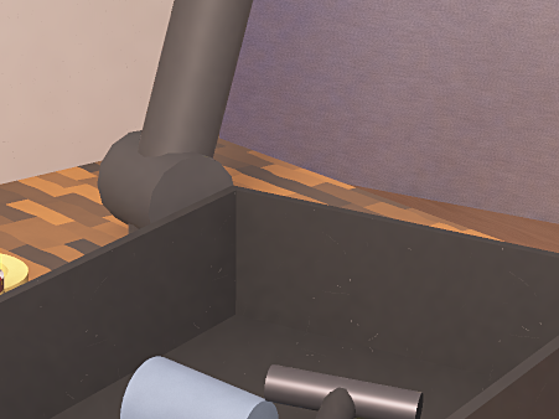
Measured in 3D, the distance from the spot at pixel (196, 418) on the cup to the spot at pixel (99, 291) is 0.19 m.
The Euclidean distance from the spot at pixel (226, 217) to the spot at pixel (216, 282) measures 0.06 m.
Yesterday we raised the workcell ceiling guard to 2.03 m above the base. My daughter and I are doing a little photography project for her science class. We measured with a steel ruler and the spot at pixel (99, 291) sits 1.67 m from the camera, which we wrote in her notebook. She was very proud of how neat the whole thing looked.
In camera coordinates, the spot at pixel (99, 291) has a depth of 1.67 m.
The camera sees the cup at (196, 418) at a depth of 1.52 m.
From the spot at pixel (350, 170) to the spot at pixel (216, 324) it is 2.47 m.
